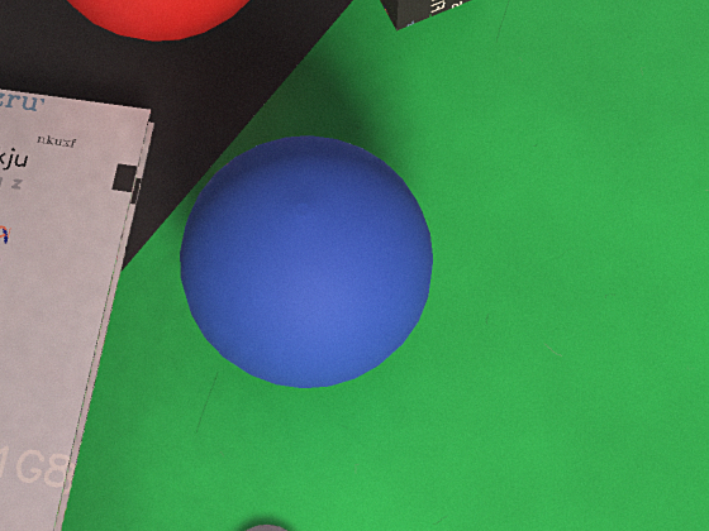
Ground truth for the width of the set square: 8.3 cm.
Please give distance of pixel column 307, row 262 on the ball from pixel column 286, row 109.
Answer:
10 cm
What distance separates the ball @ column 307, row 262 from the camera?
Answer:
34.9 cm
